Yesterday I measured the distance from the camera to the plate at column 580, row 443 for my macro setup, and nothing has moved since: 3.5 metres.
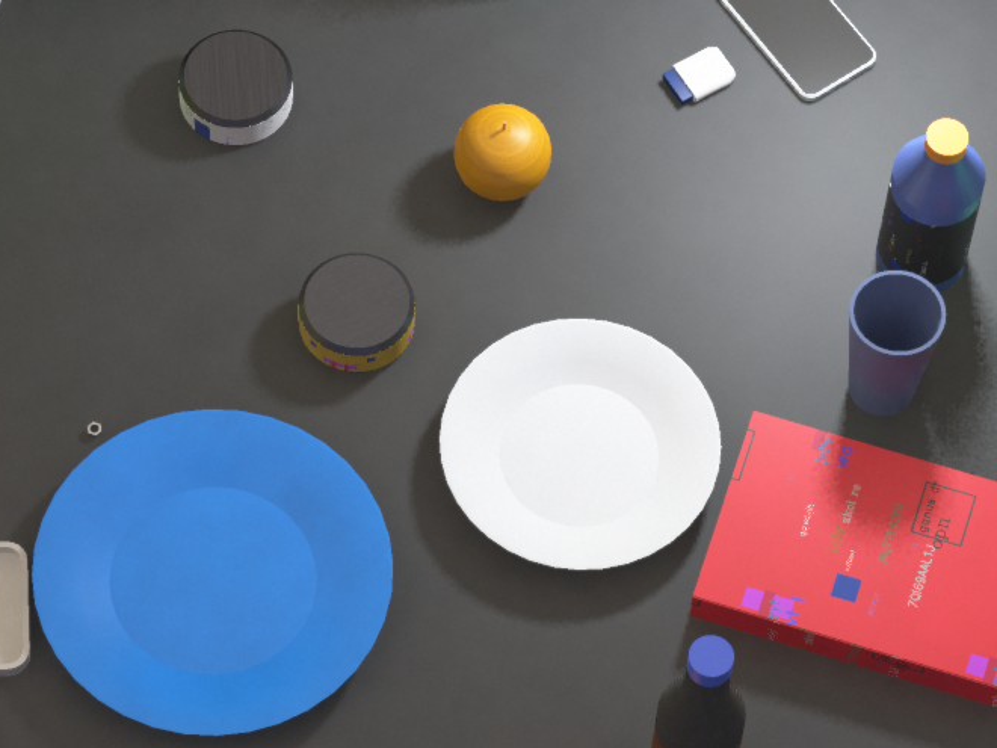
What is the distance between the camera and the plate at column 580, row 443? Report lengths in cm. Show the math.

Depth = 350.0 cm (as stated)
So the depth is 350.0 cm.
